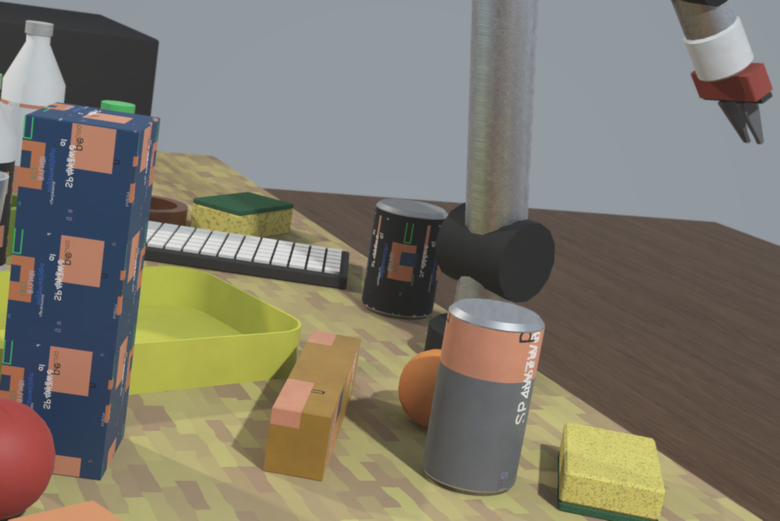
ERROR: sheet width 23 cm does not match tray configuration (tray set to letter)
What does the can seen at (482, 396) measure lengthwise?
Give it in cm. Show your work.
Depth ~ 84.7 cm
Edges: (466, 493), (499, 301)
Apparent size = sqrt((499 - 466)**2 + (493 - 301)**2) = 195 px
Focal length ~ 1250 px
Real size = depth * apparent size / focal length = 84.7 * 195 / 1250 = 13.2 cm
